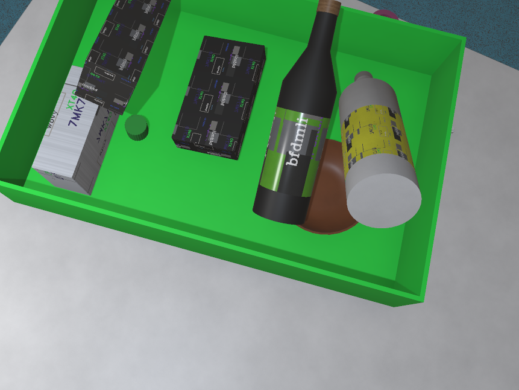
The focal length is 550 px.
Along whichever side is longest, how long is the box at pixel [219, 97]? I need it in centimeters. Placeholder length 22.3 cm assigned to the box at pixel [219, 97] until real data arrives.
19 cm
